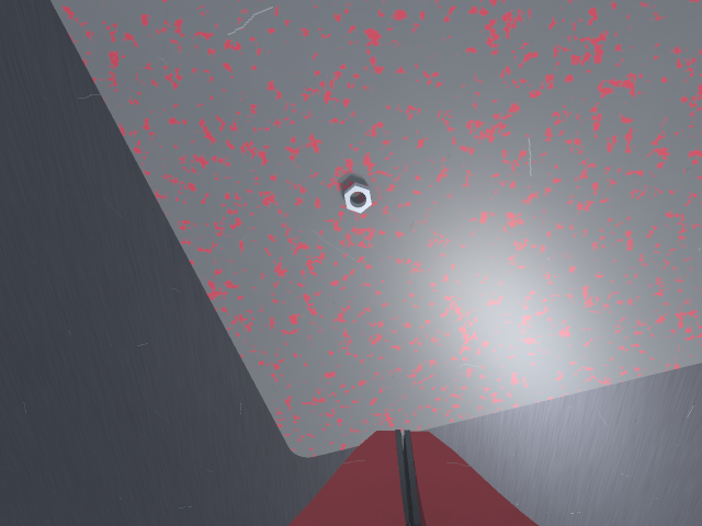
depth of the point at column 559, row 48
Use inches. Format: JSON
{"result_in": 10.6}
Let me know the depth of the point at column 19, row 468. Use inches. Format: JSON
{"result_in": 16.6}
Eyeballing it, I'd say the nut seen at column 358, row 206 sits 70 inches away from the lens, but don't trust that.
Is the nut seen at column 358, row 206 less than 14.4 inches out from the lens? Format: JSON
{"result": true}
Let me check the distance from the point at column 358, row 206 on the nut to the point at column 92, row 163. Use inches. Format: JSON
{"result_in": 6.8}
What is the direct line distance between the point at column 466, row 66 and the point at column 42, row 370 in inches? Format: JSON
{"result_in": 15.1}
